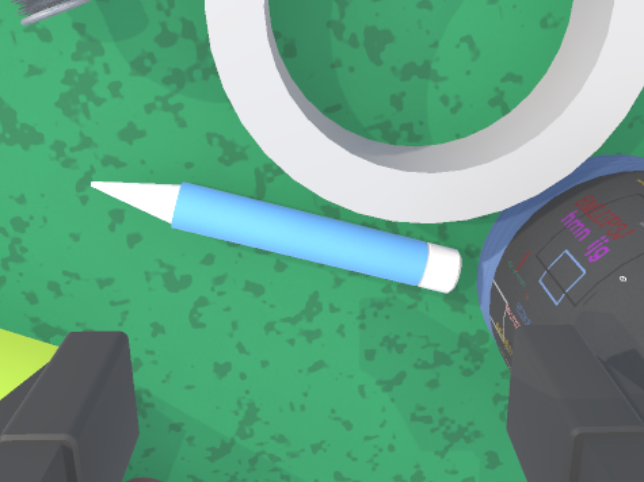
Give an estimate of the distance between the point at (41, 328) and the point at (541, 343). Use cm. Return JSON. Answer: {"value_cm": 15}
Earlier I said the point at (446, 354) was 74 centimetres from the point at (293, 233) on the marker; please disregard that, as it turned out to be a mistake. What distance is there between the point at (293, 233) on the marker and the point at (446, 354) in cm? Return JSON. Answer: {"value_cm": 6.4}
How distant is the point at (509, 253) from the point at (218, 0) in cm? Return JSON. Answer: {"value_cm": 9.4}
